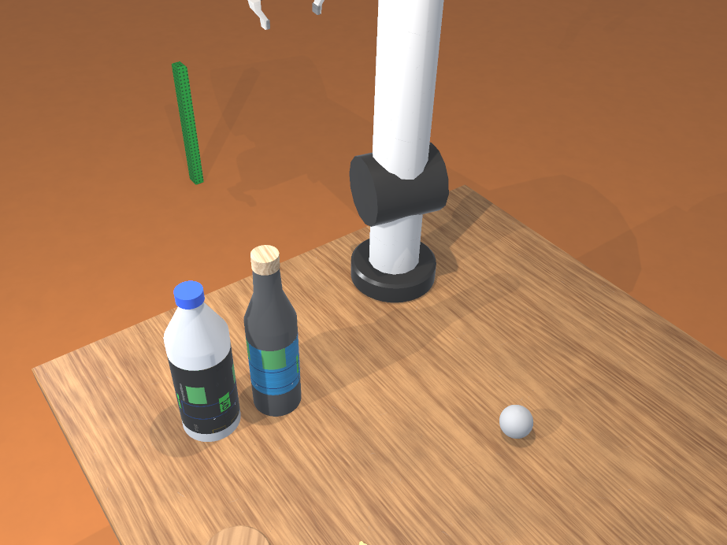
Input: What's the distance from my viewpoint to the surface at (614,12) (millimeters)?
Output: 3699 mm.
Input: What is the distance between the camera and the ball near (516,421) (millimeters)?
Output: 842 mm.
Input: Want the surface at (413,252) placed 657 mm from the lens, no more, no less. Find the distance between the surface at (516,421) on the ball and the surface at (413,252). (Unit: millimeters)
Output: 295 mm.
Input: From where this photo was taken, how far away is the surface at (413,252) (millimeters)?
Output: 1028 mm.
